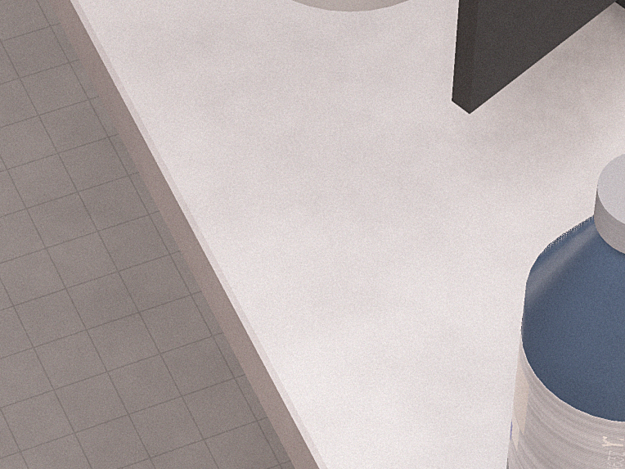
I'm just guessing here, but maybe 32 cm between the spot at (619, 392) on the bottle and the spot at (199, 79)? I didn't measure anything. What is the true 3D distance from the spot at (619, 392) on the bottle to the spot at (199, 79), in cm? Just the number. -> 28.6
